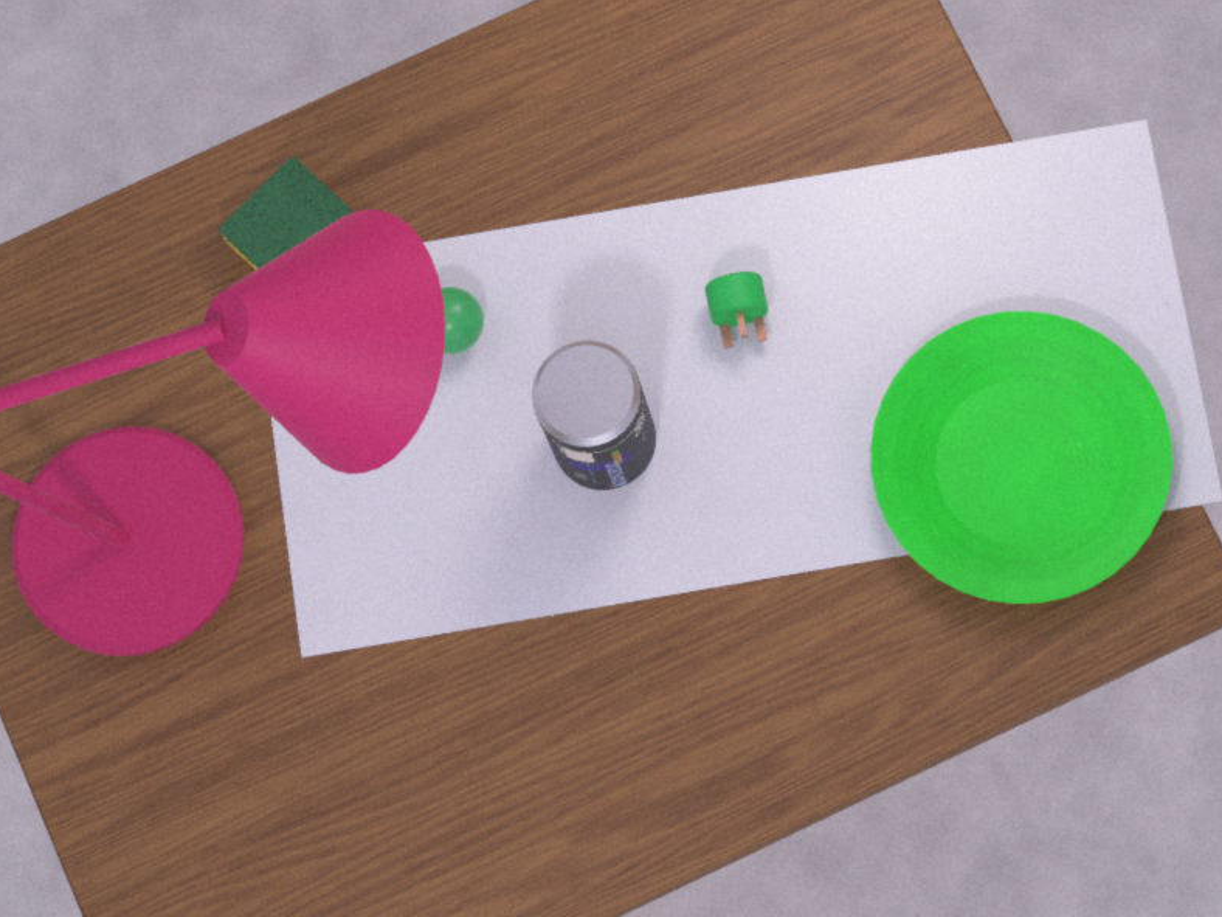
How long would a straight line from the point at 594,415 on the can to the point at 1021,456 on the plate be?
0.28 meters
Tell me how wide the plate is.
0.19 meters
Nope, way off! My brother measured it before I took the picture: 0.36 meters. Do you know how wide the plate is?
0.36 meters
